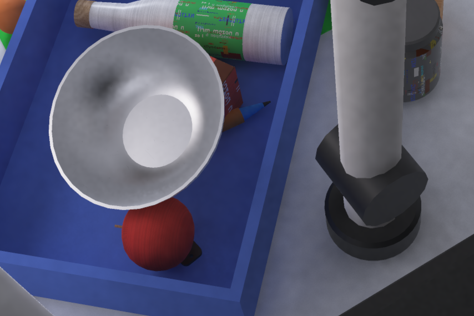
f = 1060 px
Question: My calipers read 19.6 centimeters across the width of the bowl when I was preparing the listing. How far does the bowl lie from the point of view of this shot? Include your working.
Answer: Physical size ≈ 19.6 cm (from the question)
Endpoints: (49, 117), (223, 117)
Size in pixels = 223 - 49 = 174 px
Depth = focal length * physical size / size in pixels = 1060 * 19.6 / 174 = 119.4 cm
